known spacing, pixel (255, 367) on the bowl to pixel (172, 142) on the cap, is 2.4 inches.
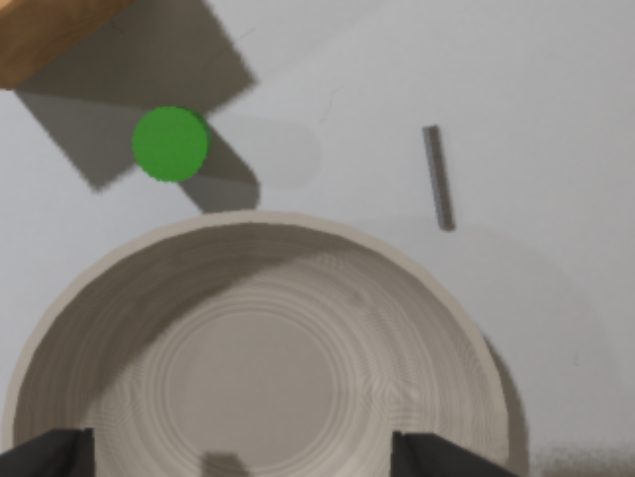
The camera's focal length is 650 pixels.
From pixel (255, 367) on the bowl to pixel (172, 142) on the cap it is 2.4 inches.
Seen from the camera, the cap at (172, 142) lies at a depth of 4.9 inches.
